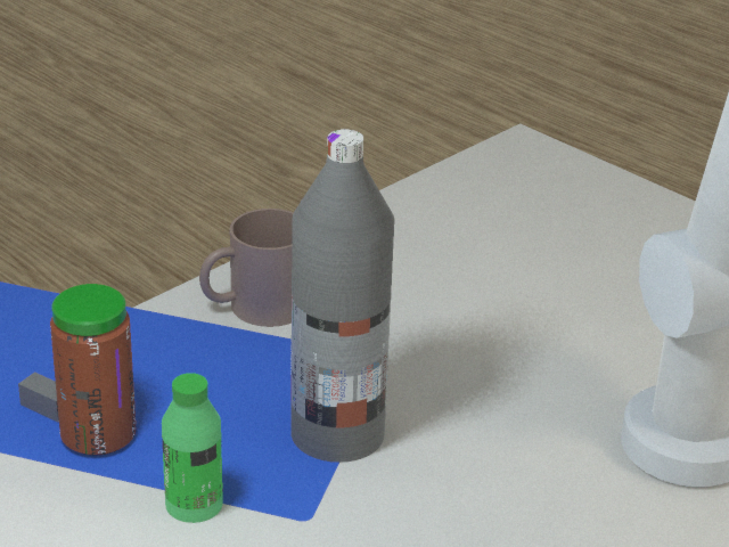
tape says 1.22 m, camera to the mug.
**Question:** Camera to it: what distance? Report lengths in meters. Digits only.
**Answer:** 1.22

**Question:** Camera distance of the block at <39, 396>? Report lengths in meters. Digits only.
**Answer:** 1.14

